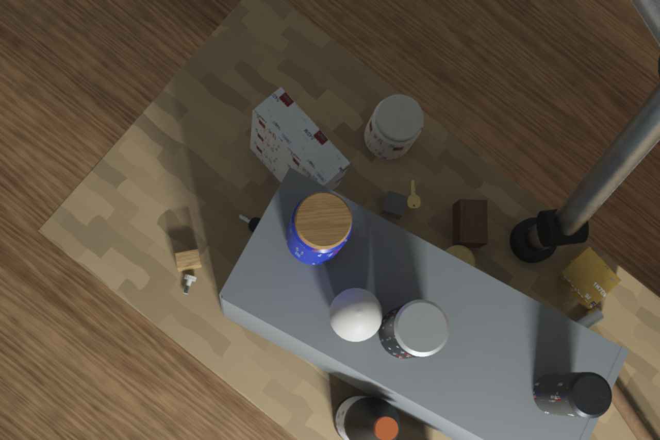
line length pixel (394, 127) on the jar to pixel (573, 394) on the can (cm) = 55.4
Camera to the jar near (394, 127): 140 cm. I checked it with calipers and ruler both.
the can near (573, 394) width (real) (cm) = 4.9
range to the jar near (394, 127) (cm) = 140
